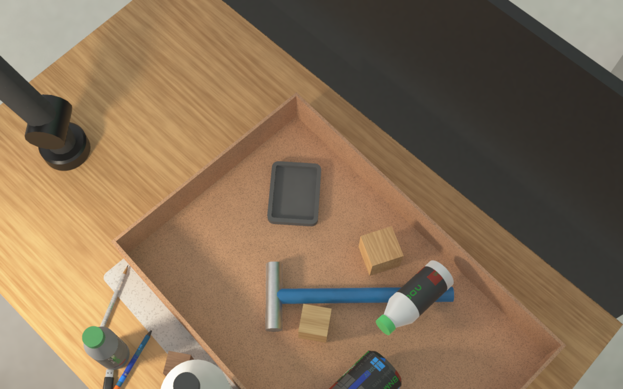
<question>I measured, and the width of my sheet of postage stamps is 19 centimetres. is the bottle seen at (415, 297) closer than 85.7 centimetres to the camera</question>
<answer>No.</answer>
